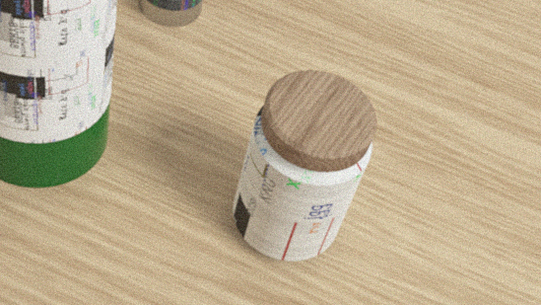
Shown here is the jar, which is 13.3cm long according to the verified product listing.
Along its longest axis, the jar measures 13.3cm.
